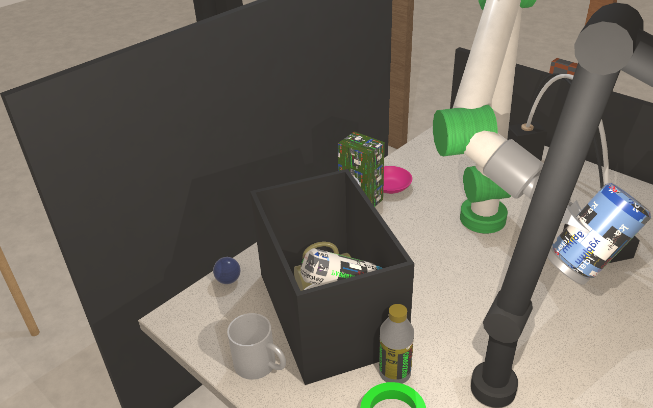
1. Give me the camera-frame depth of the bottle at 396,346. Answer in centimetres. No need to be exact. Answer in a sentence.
Relative to the camera, the bottle at 396,346 sits at a depth of 102 cm.
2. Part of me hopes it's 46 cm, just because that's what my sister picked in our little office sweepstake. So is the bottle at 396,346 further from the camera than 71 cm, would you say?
yes
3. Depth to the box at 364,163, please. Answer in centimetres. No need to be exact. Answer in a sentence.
The box at 364,163 has a depth from the camera of 140 cm.
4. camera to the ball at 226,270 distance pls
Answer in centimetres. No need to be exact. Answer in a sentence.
Along the camera's viewing axis, the ball at 226,270 is 126 cm out.
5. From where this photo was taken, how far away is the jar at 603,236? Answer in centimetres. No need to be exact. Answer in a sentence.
Seen from the camera, the jar at 603,236 lies at a depth of 93 cm.
